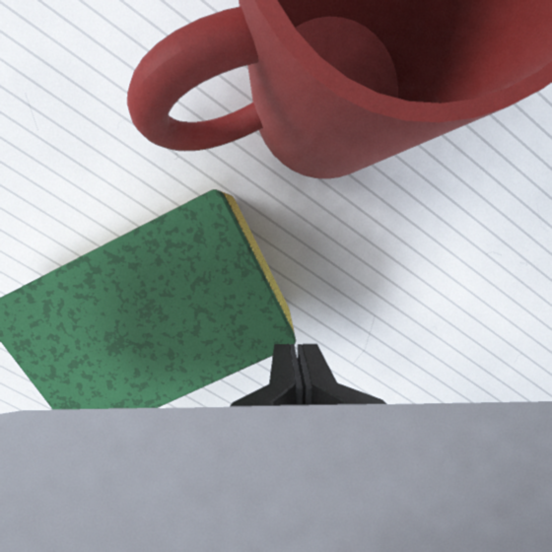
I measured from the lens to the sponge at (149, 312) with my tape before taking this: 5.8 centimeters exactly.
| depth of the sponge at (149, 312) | 5.8 centimeters |
